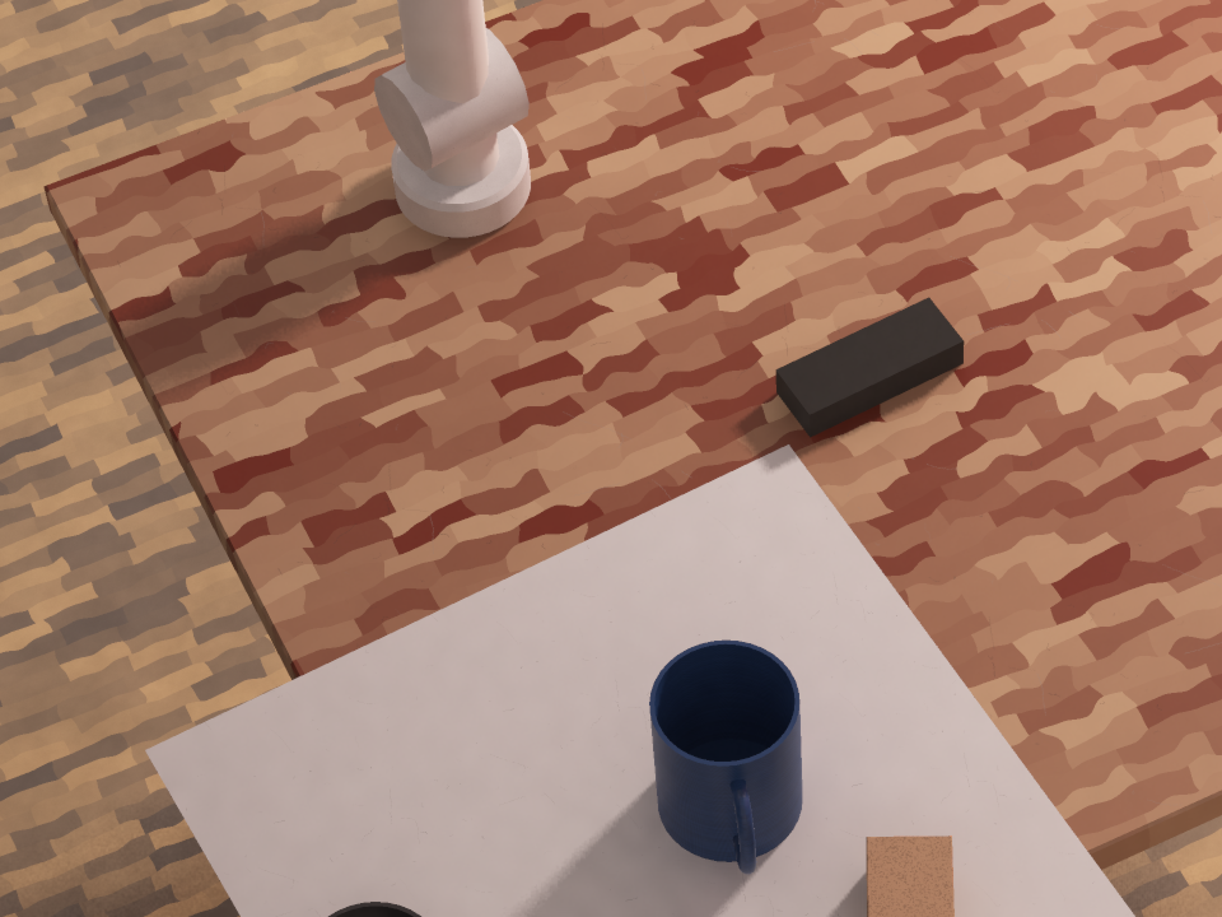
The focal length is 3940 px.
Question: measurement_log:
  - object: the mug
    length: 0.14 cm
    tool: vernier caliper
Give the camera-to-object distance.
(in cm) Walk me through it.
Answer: 0.14 cm can't be right, so I'll go by the picture.
True size ≈ 13.7 cm
Endpoints: (723, 640), (729, 861)
Size in the image = √((729 - 723)² + (861 - 640)²) = 221 px
Depth = focal length · true size / size in the image = 3940 · 13.7 / 221 = 244.2 cm
